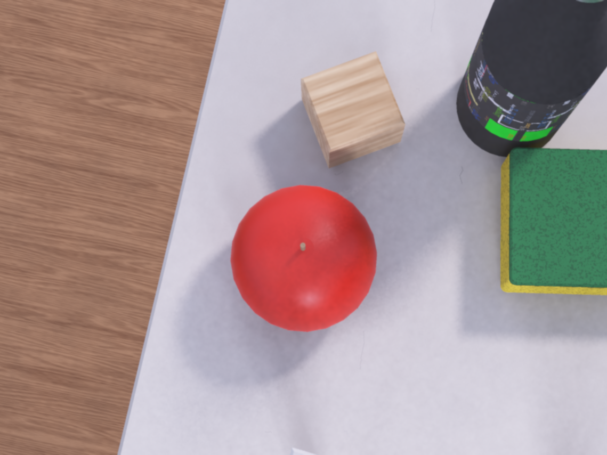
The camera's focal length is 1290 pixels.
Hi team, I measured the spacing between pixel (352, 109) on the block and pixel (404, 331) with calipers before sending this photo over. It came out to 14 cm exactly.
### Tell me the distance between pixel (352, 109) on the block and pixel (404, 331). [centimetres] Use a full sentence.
The distance from pixel (352, 109) on the block to pixel (404, 331) is 14 cm.

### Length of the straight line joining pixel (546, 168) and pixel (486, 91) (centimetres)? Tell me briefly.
The 3D distance between pixel (546, 168) and pixel (486, 91) comes to 8 cm.

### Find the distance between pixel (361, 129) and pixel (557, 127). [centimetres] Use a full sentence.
Measured in 3D, the distance from pixel (361, 129) to pixel (557, 127) is 11 cm.

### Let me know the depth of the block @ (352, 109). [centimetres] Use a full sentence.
Seen from the camera, the block @ (352, 109) lies at a depth of 76 cm.

